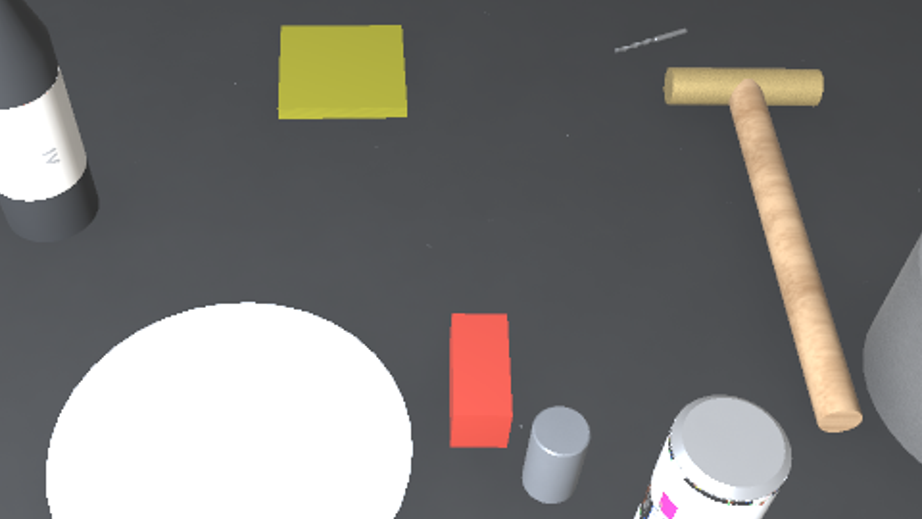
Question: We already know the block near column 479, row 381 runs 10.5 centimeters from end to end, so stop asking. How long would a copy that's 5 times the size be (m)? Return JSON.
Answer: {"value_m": 0.525}

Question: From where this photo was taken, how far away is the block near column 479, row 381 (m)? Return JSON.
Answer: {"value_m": 0.829}

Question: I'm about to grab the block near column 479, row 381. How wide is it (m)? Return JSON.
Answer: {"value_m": 0.046}

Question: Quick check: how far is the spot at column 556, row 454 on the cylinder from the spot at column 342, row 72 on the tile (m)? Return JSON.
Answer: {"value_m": 0.501}

